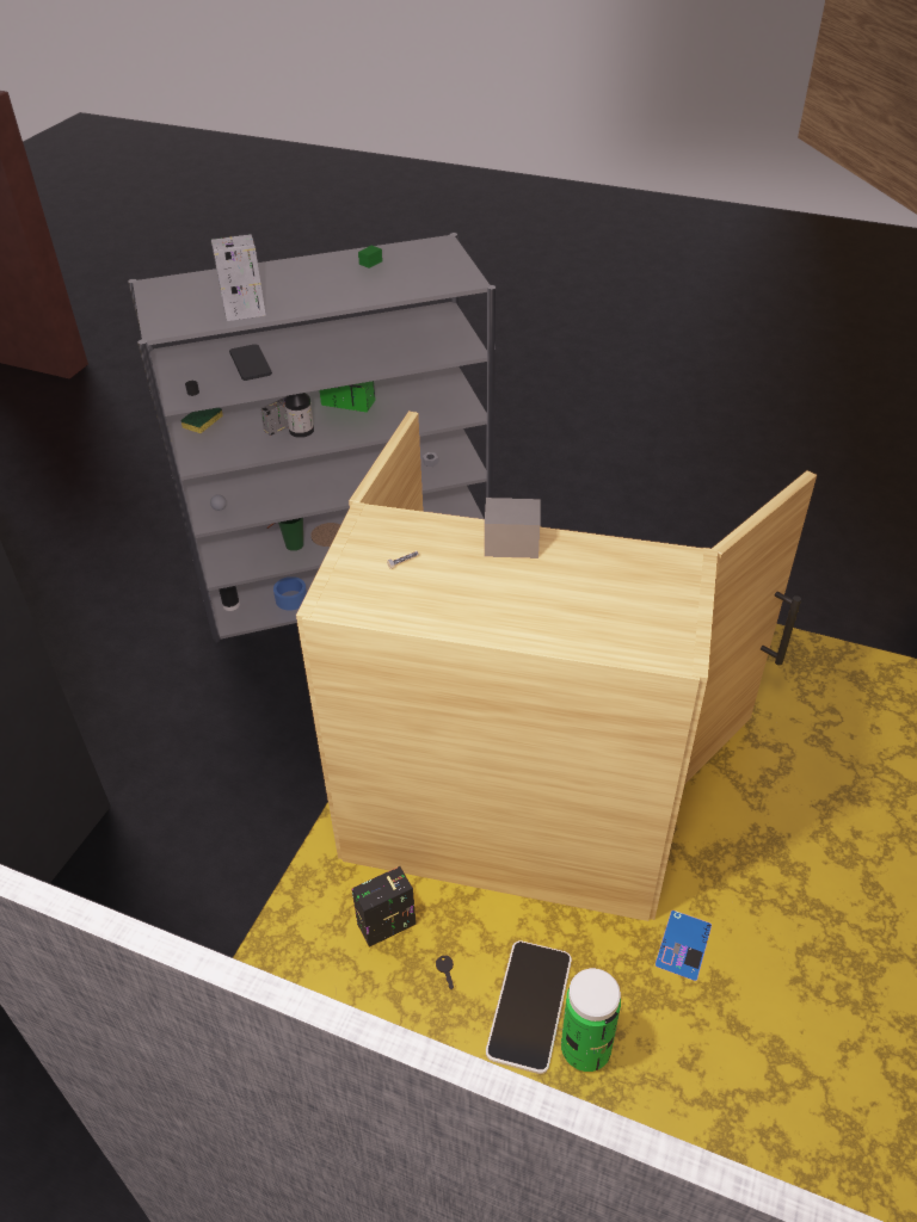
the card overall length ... 8 centimetres.
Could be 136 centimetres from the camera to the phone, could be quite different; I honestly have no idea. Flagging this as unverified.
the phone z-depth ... 127 centimetres.
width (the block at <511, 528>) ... 6 centimetres.
